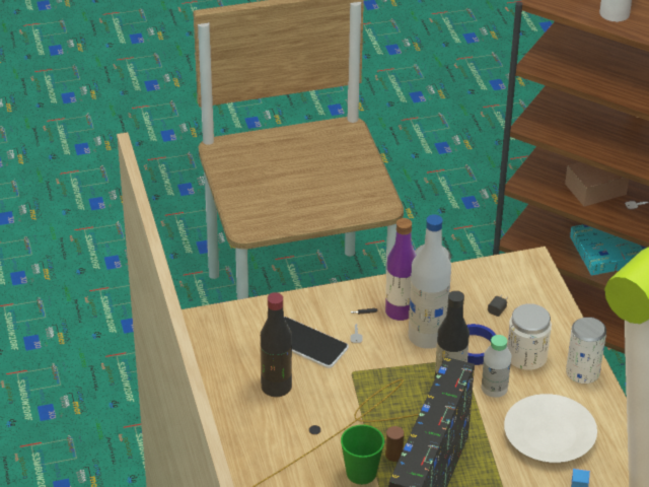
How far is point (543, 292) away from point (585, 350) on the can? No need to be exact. 1 foot
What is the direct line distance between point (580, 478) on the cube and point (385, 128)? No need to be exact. 8 feet
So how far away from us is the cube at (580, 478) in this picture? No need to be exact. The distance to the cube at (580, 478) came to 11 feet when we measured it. 11 feet
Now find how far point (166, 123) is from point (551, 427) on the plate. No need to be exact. 8 feet
